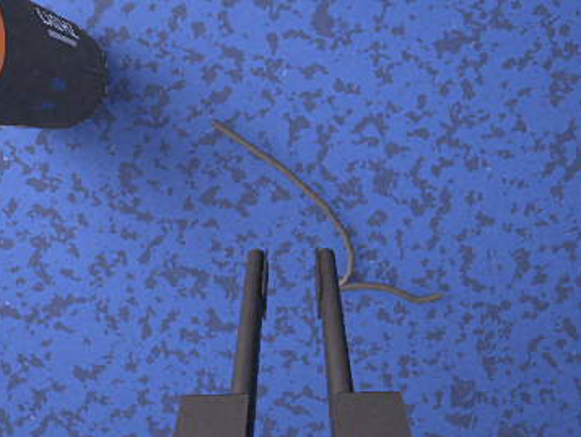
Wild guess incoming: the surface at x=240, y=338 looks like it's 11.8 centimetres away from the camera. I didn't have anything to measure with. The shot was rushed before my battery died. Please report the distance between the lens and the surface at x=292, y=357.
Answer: Roughly 30.5 centimetres.
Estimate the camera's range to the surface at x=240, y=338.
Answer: It's about 13.5 centimetres away.
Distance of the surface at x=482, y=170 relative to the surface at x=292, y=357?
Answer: Roughly 17.3 centimetres in a straight line.
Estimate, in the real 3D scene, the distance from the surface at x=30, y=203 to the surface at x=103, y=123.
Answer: Close to 7 centimetres.
